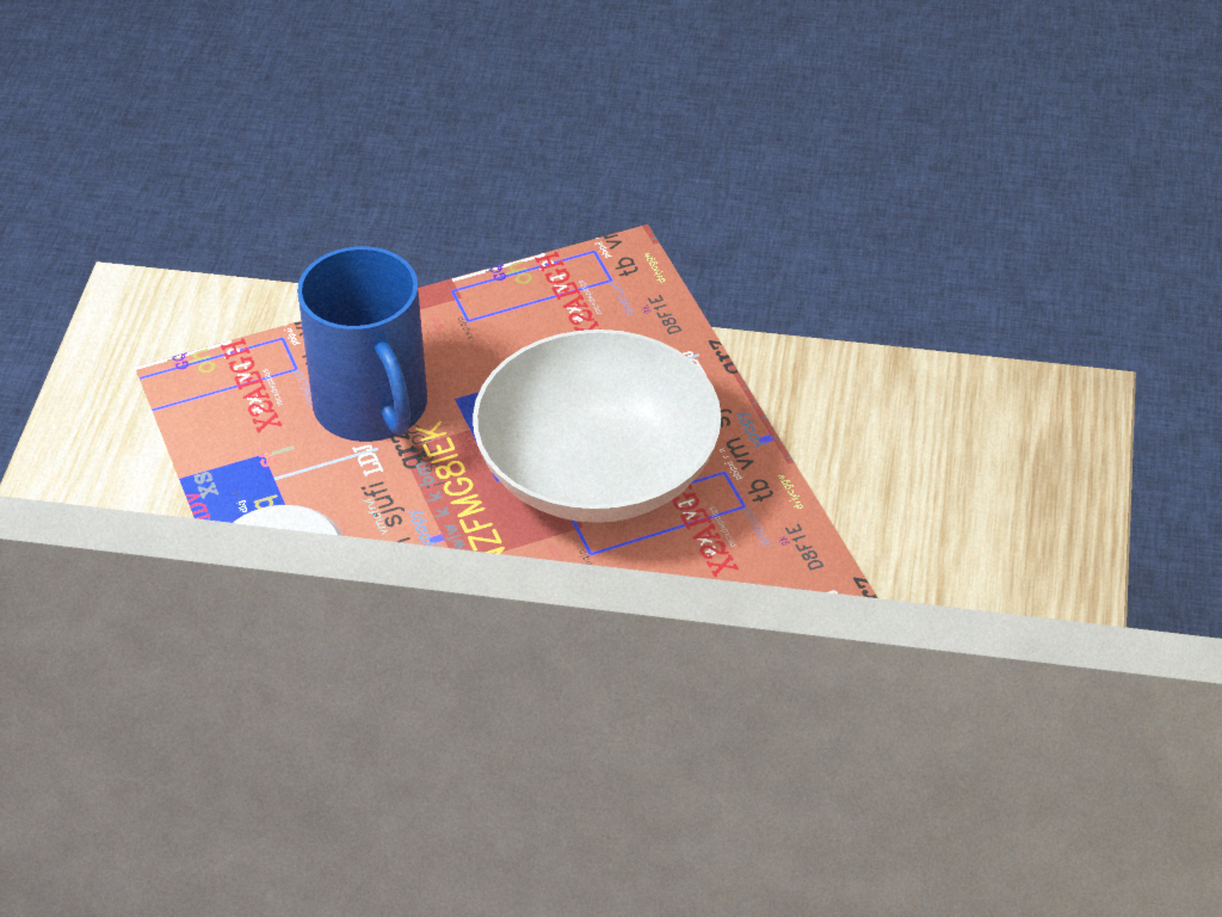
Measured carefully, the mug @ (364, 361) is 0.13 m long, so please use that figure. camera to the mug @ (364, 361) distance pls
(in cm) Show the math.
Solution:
Real span ≈ 13.0 cm (given)
Edge pixels: (352, 247), (376, 440)
Span in the image = √((376 - 352)² + (440 - 247)²) = 194 px
Focal length ≈ 2640 px
Distance from the camera = focal length · real span / span in the image = 2640 · 13.0 / 194 = 176.9 cm
